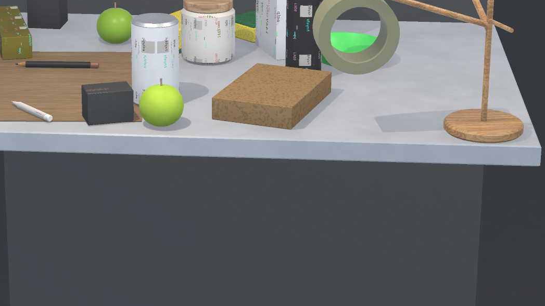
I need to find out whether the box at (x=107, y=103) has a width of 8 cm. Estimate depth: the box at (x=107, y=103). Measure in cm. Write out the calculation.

True size ≈ 6.9 cm
Opposite edges: (82, 105), (133, 101)
Size in pixels = sqrt((133 - 82)^2 + (105 - 101)^2) = 51 px
Focal length ≈ 1480 px
Depth = focal length * true size / size in pixels = 1480 * 6.9 / 51 = 200.2 cm
